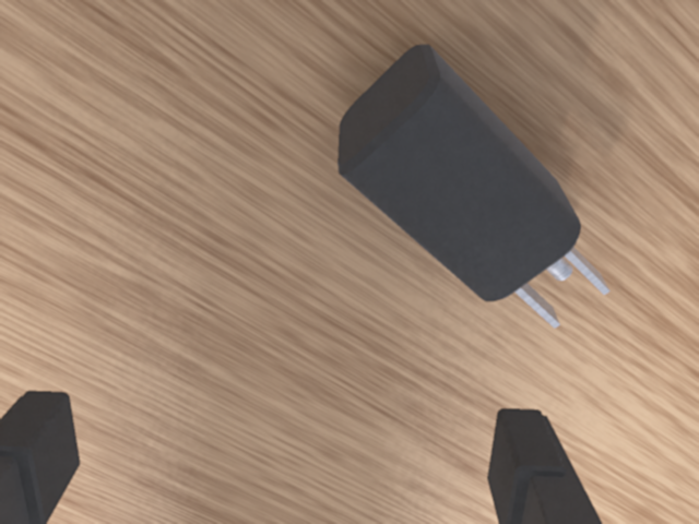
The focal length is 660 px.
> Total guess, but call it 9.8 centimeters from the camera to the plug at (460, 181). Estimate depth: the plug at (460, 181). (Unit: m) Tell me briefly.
About 0.118 metres from the camera.
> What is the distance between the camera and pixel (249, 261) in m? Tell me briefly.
0.163 metres.
